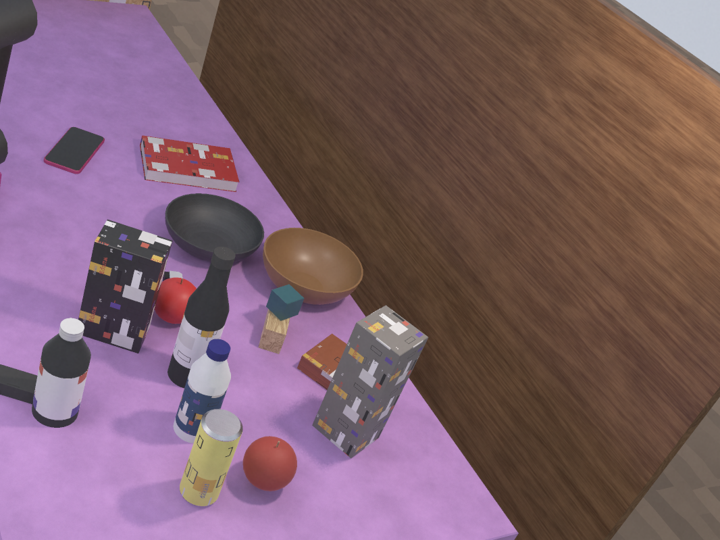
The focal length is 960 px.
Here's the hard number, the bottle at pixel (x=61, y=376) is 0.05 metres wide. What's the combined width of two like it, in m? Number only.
0.1
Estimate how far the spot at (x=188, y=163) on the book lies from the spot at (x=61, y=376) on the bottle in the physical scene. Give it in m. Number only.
0.61
